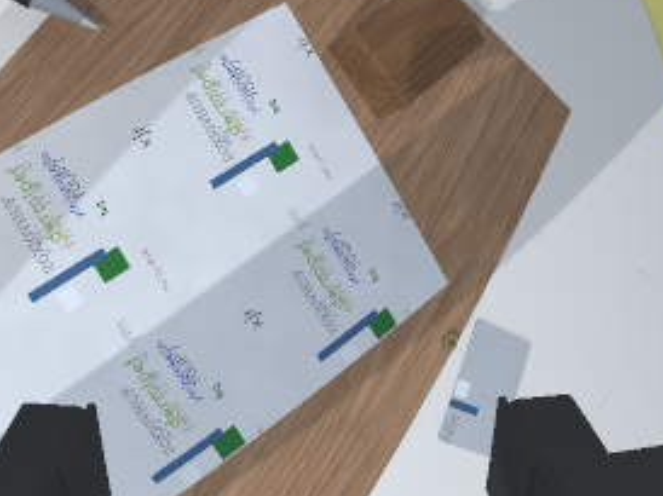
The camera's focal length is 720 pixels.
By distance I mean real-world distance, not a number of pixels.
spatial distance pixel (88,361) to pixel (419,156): 245 mm
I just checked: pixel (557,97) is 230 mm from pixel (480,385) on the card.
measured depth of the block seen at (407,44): 430 mm
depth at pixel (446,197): 482 mm
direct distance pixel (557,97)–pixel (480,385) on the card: 230 mm
